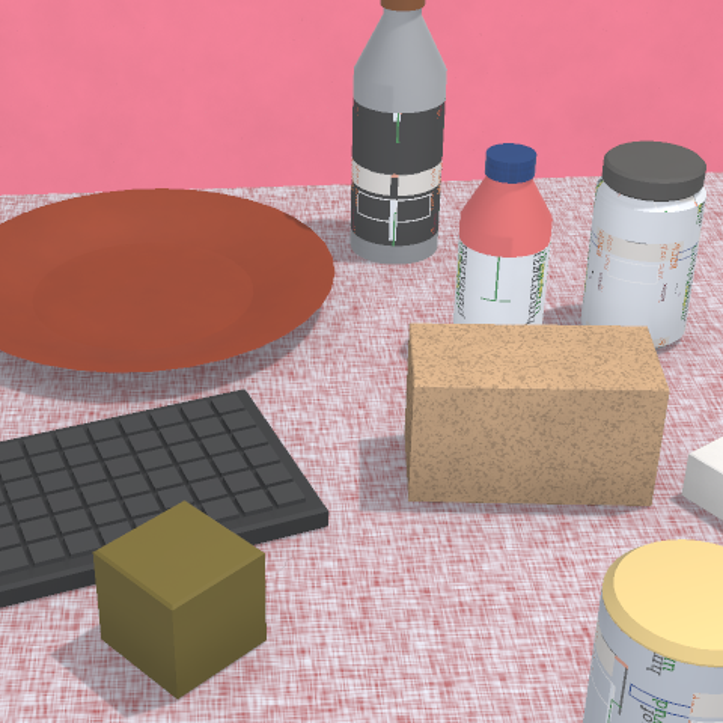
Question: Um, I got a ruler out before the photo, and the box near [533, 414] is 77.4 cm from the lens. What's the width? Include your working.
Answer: Depth = 77.4 cm (given)
Opposite edges: (405, 412), (664, 416)
Size in the image = √((664 - 405)² + (416 - 412)²) = 259 px
Focal length ≈ 1450 px
Actual size = depth · size in the image / focal length = 77.4 · 259 / 1450 = 13.8 cm
